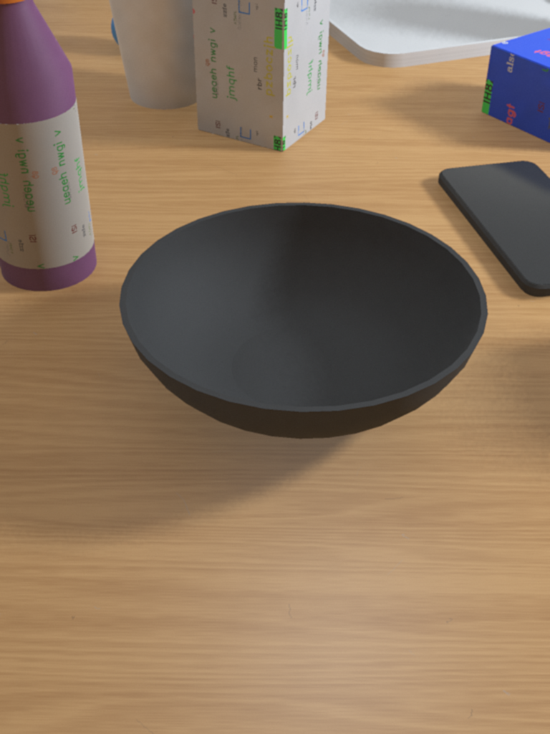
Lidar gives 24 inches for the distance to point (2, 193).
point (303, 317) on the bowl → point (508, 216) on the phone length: 8 inches
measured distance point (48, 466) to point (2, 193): 8 inches
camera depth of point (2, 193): 24 inches
